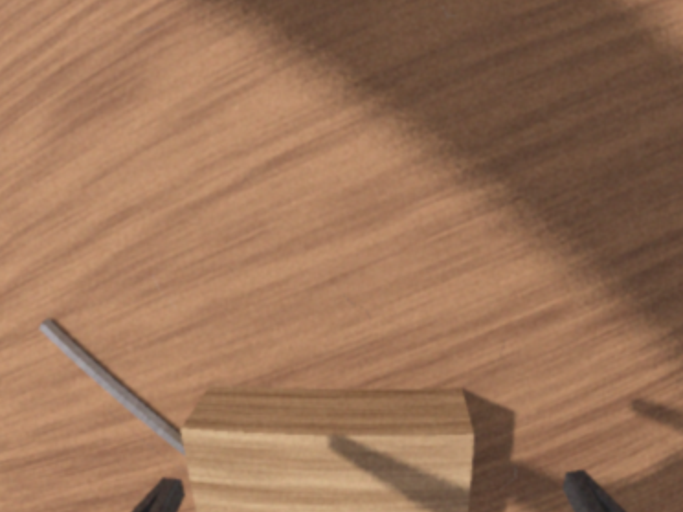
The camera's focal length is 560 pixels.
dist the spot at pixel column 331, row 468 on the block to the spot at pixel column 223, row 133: 10.6 cm
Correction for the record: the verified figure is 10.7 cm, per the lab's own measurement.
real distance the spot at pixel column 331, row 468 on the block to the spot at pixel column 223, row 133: 10.7 cm
